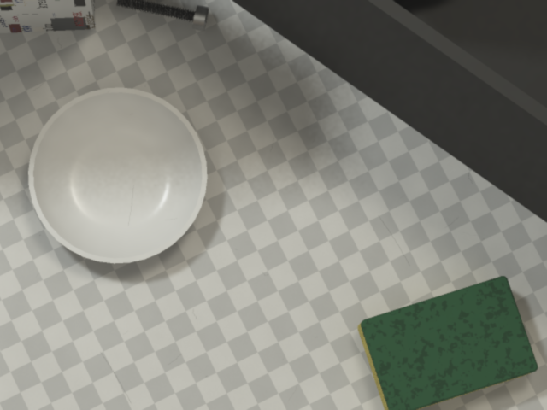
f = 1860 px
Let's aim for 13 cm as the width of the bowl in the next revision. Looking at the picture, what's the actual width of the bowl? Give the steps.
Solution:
Depth: about 109.9 cm
Opposite edges: (28, 175), (206, 175)
Size in the image = 206 - 28 = 178 px
Physical size = depth * size in the image / focal length = 109.9 * 178 / 1860 = 10.5 cm
